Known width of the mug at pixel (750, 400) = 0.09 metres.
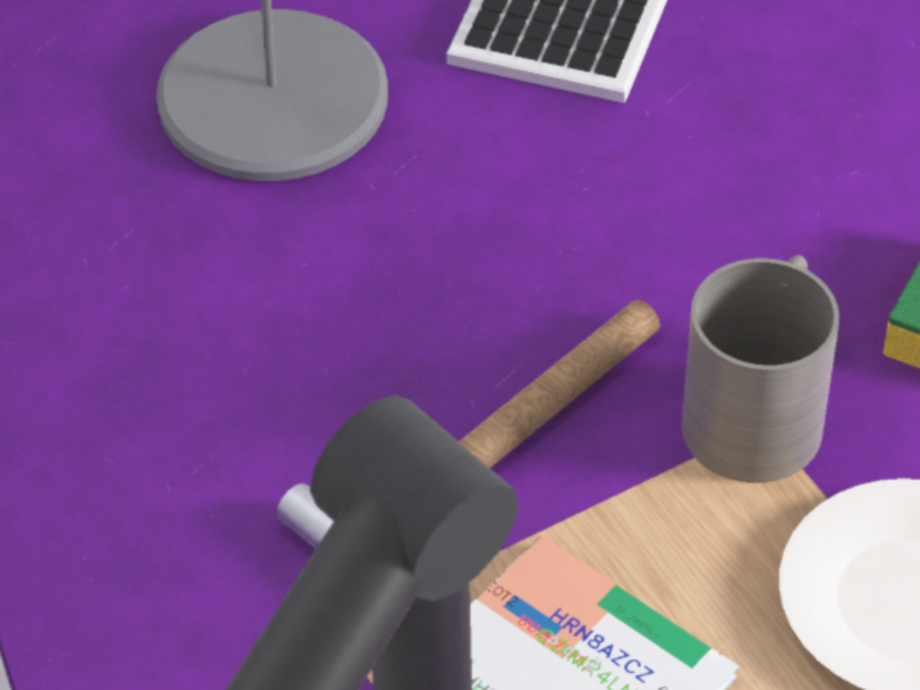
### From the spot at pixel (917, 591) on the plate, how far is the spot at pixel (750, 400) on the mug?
0.16 metres.

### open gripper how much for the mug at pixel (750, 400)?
0.09 metres.

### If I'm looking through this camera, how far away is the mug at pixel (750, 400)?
1.78 metres.

